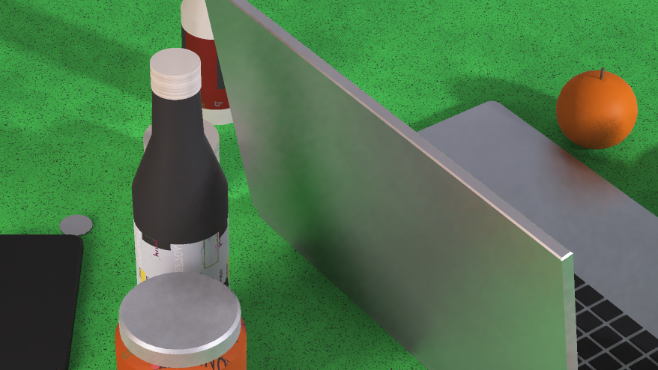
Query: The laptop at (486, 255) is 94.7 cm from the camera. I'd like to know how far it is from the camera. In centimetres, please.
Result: 94.7
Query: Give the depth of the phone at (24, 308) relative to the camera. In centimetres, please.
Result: 114
